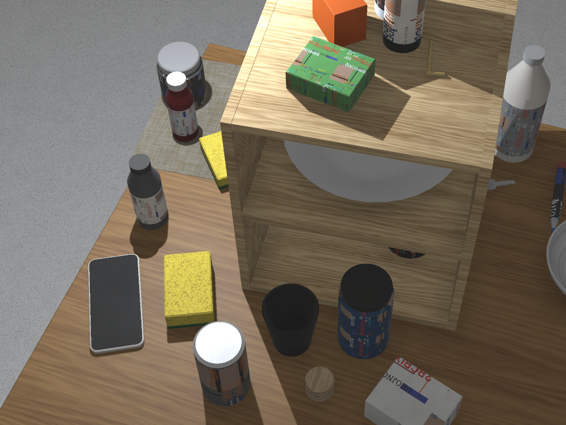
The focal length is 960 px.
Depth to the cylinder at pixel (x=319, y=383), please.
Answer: Roughly 126.5cm.
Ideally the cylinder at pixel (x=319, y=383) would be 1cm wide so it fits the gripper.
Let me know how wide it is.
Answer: Roughly 3.7cm.
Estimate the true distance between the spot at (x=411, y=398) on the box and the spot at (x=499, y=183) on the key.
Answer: Roughly 41.9cm.
